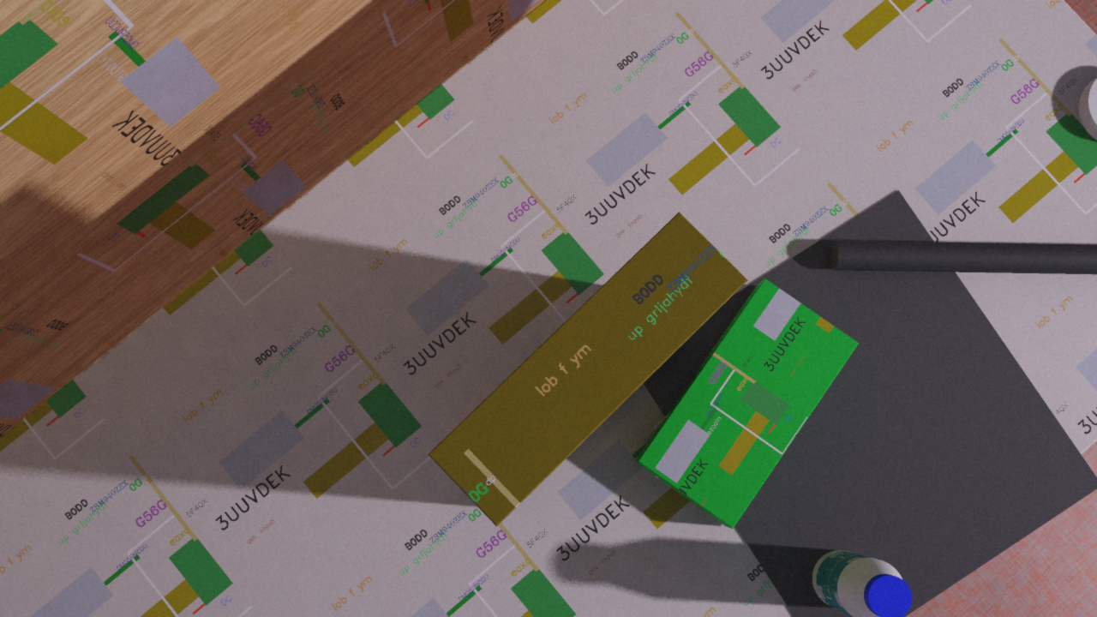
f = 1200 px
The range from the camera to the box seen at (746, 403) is 0.952 meters.
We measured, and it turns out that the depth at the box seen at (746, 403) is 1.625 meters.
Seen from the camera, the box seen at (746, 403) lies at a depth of 1.625 meters.
